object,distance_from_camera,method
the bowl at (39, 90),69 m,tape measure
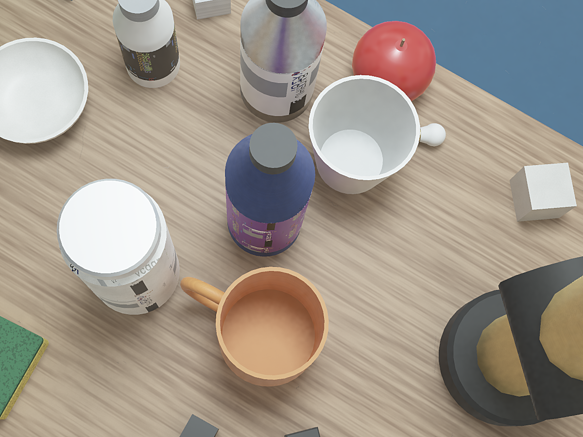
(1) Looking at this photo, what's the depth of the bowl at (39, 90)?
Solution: It looks closer to 69 cm, so I'd double-check that 69 m.
